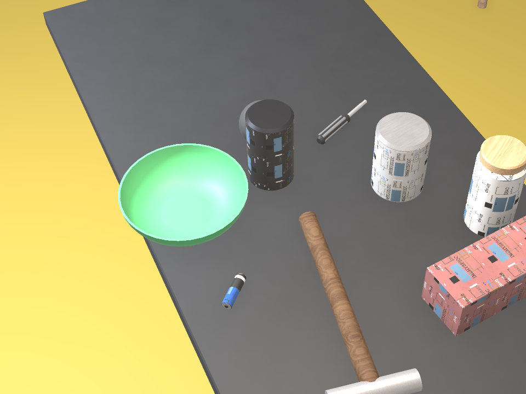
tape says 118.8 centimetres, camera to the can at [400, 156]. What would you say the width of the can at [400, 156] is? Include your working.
Depth ≈ 118.8 cm (your figure)
Edges: (373, 153), (427, 160)
Apparent span = √((427 - 373)² + (160 - 153)²) = 54 px
Focal length ≈ 890 px
Real span = depth · apparent span / focal length = 118.8 · 54 / 890 = 7.2 cm
